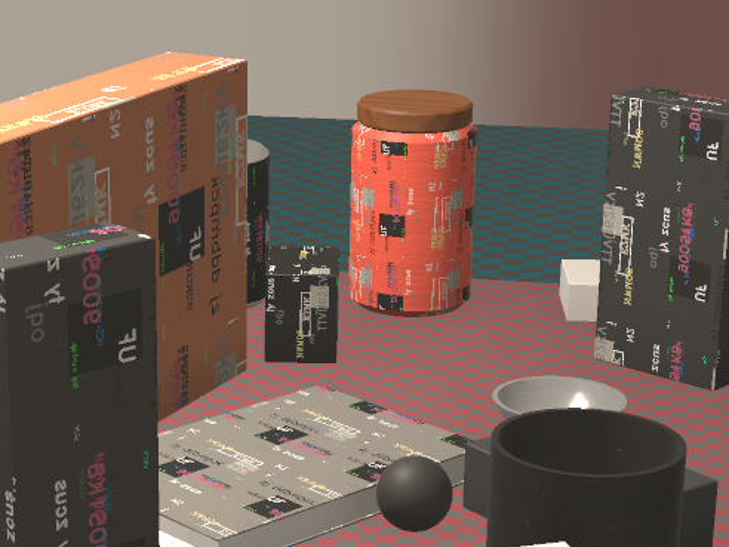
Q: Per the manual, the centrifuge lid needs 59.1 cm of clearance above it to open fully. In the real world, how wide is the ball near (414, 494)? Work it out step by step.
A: Distance from the camera ≈ 105.7 cm
Opposite edges: (388, 466), (440, 519)
Size in pixels = √((440 − 388)² + (519 − 466)²) = 74 px
Focal length ≈ 2050 px
Physical size = distance from the camera × size in pixels / focal length = 105.7 × 74 / 2050 = 3.8 cm
